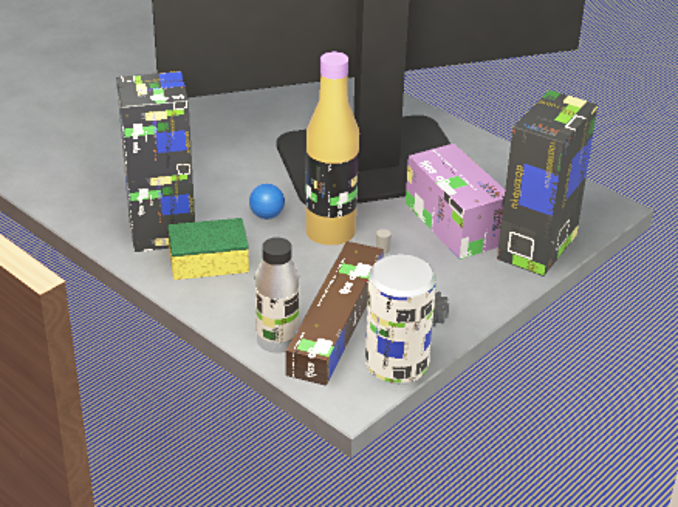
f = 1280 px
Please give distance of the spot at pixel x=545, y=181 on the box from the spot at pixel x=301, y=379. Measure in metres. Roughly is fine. 0.3
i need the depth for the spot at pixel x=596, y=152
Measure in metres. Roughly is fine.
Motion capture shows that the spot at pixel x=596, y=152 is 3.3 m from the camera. 3.3
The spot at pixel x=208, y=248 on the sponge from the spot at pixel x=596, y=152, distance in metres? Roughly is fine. 2.1
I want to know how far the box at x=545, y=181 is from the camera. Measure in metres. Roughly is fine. 1.4
